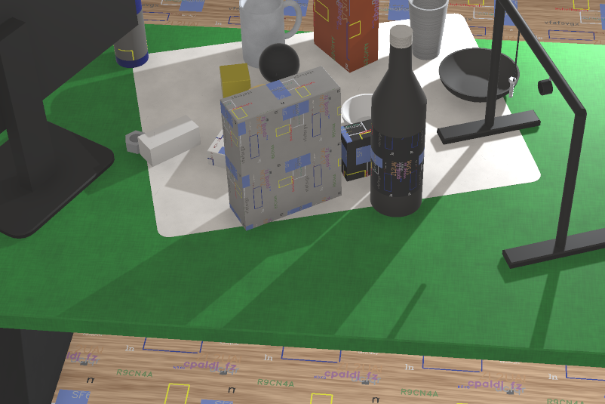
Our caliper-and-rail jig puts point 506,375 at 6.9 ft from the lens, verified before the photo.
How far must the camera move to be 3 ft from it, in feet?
3.9 ft

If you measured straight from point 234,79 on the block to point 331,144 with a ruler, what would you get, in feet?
approximately 0.8 ft

